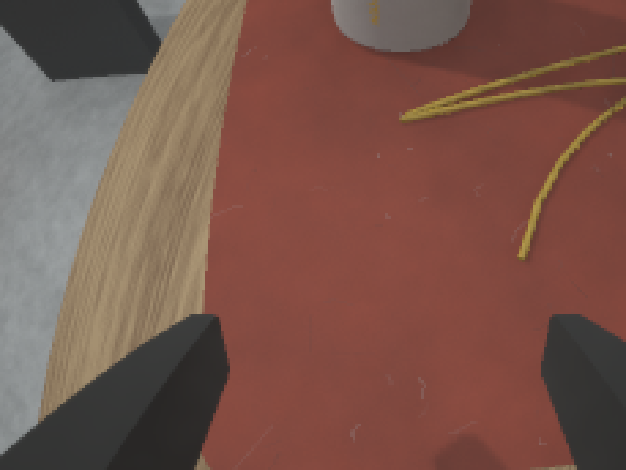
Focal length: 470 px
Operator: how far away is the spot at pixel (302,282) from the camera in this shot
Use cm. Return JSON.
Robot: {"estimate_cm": 17.1}
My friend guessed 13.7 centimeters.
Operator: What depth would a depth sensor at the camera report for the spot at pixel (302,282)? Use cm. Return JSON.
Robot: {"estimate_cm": 17.1}
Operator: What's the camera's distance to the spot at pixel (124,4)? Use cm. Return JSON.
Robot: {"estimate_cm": 110.9}
